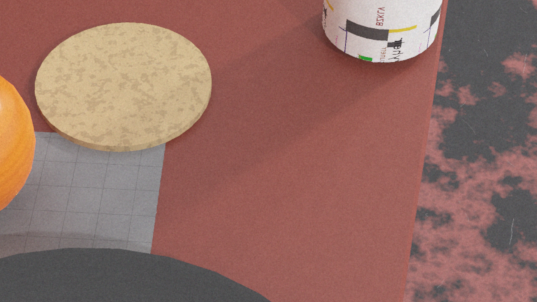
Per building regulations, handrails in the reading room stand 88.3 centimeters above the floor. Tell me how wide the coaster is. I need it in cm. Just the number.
9
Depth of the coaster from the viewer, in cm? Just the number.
60.6
